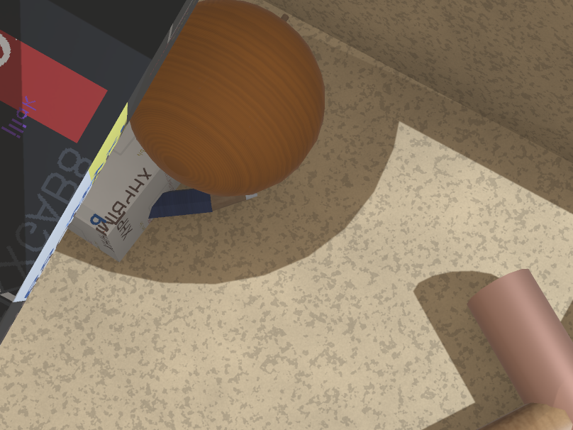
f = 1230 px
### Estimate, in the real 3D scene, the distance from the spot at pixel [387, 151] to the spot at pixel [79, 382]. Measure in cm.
15 centimetres

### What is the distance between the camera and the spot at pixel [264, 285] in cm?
47.6 centimetres

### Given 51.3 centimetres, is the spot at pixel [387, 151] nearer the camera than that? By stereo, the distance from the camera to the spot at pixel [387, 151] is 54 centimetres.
no

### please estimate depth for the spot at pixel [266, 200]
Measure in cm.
53.4 centimetres

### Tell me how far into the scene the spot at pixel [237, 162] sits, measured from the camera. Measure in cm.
45.5 centimetres

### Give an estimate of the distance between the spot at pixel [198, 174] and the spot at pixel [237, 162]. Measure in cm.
1.8 centimetres

